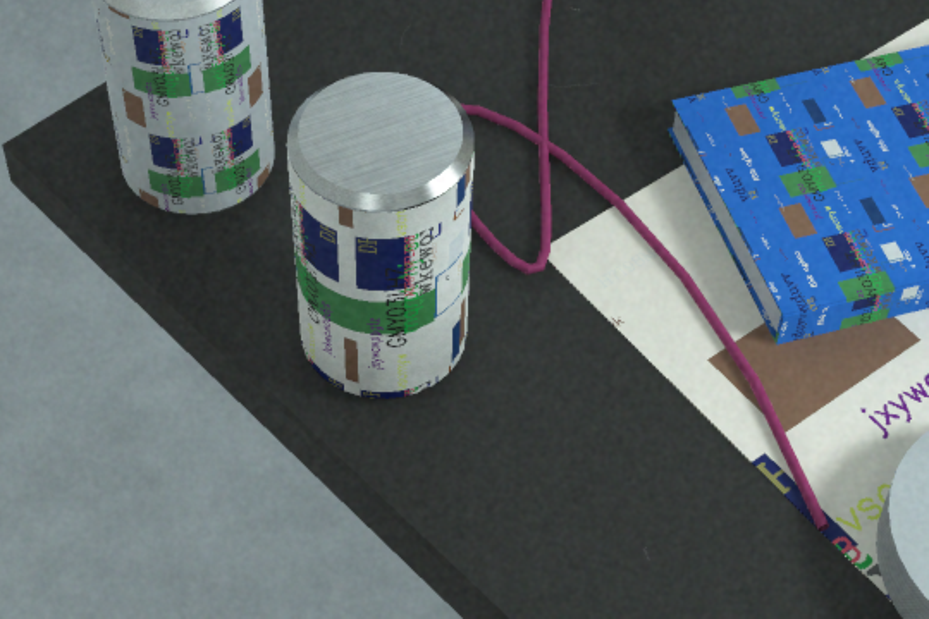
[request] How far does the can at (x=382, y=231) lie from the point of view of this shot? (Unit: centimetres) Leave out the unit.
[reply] 65
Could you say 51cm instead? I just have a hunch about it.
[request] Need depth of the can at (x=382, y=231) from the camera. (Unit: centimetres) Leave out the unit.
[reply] 65
